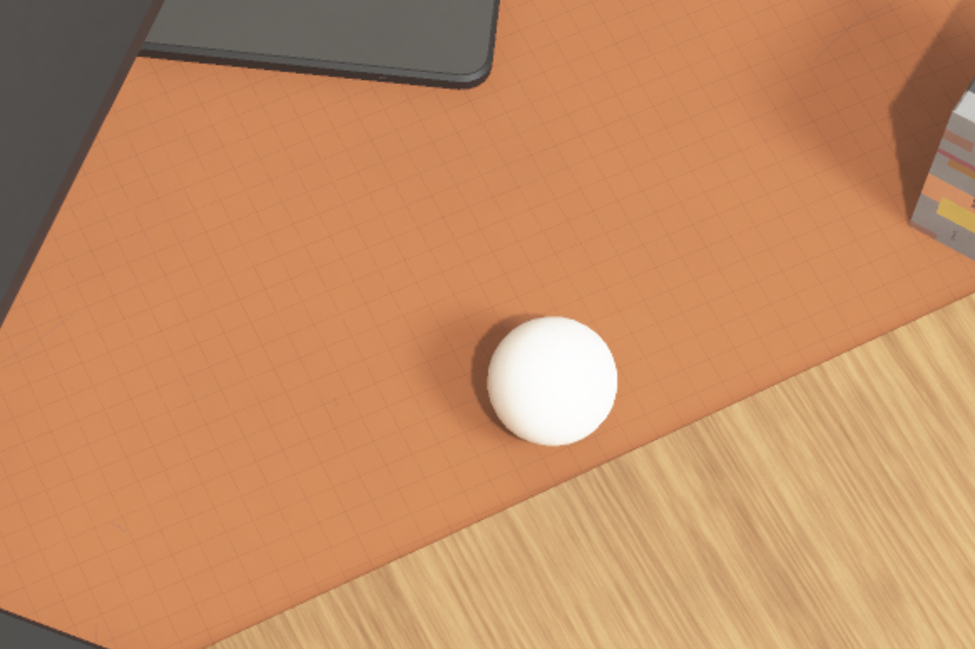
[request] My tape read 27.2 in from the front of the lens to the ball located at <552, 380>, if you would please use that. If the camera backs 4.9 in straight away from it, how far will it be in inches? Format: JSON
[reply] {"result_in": 32.1}
